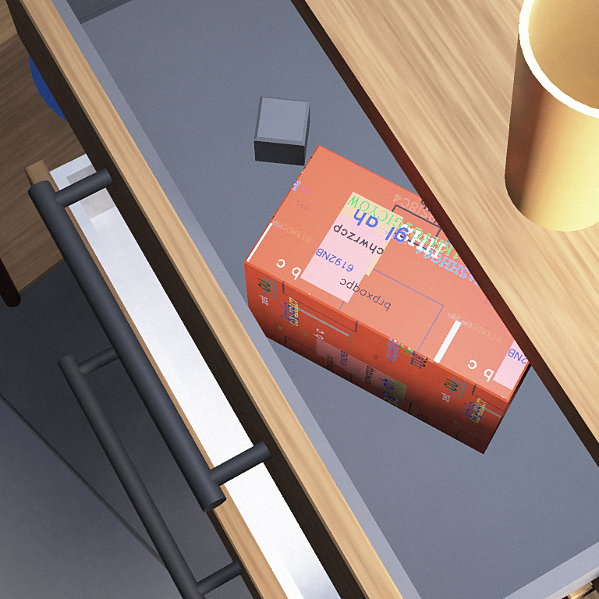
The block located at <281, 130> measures 0.025 m across.
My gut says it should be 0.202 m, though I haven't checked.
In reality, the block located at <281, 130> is 0.025 m wide.
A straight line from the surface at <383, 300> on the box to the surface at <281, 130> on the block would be 0.129 m long.
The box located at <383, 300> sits 0.561 m from the camera.
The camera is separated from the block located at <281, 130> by 0.652 m.
